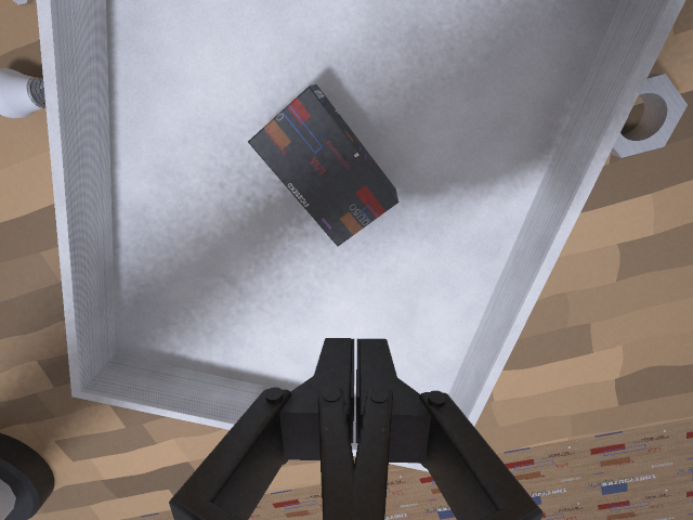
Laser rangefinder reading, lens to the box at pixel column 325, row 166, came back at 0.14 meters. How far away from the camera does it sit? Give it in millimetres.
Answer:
140 millimetres
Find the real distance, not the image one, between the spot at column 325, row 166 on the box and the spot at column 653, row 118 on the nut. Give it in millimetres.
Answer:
Approximately 116 millimetres
